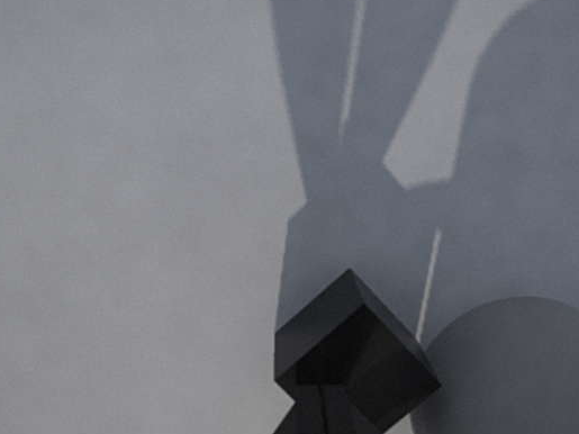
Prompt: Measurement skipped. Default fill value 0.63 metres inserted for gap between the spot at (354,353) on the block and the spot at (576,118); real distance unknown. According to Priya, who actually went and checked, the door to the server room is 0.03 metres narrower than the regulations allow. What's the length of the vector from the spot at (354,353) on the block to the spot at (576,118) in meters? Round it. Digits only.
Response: 0.09

